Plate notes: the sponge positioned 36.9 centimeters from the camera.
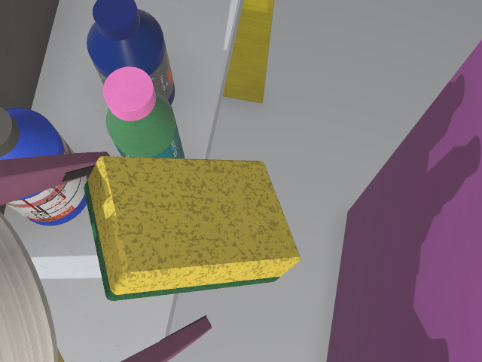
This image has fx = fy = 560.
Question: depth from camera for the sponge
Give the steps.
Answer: Depth ≈ 36.9 cm (from the question)
So the depth is 36.9 cm.
